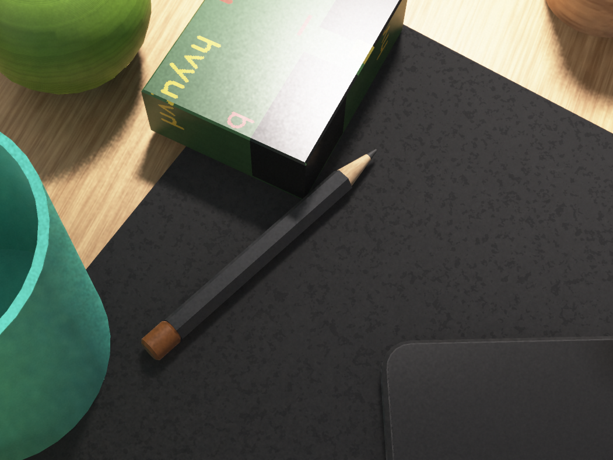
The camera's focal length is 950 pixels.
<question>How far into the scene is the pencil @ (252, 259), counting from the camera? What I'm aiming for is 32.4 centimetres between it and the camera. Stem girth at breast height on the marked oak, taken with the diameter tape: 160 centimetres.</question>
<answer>34.2 centimetres</answer>
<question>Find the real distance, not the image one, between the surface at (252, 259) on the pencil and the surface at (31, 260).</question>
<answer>8.2 centimetres</answer>
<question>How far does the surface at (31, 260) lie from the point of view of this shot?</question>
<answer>34.6 centimetres</answer>
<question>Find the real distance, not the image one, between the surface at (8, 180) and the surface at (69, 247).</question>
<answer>3 centimetres</answer>
